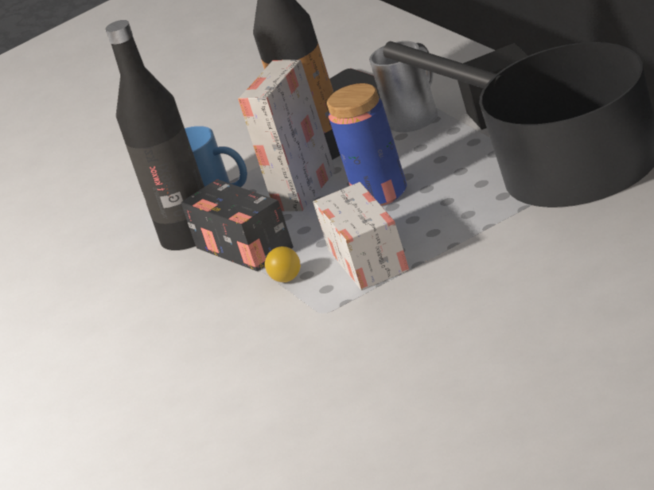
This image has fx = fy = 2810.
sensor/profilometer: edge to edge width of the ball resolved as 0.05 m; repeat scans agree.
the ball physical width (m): 0.05
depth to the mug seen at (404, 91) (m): 4.3
